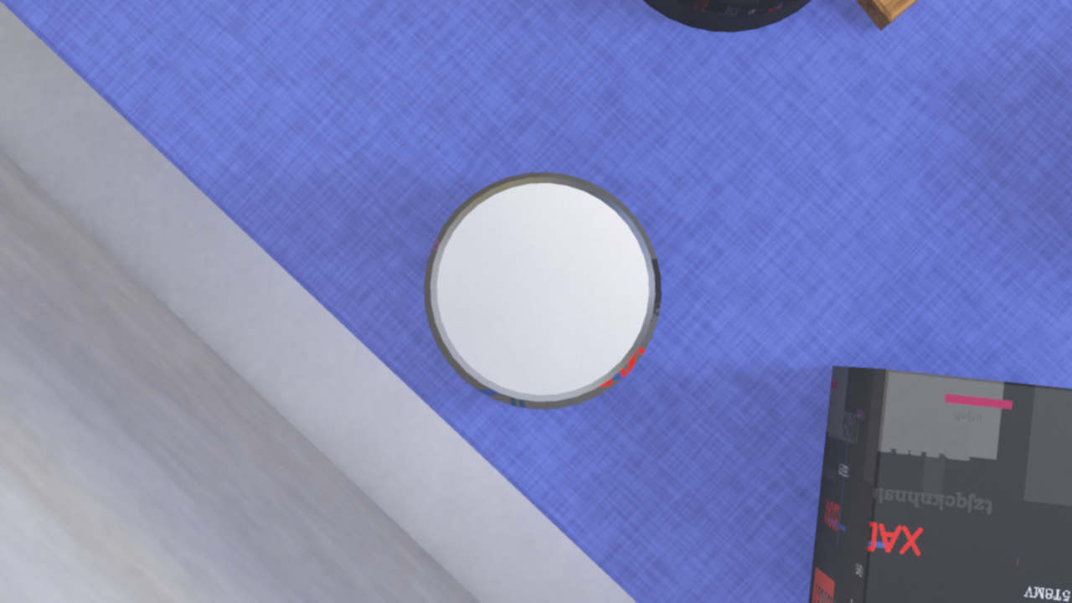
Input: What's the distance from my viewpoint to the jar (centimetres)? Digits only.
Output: 65.9
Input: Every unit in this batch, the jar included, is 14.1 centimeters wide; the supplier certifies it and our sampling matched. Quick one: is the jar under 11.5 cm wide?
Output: No
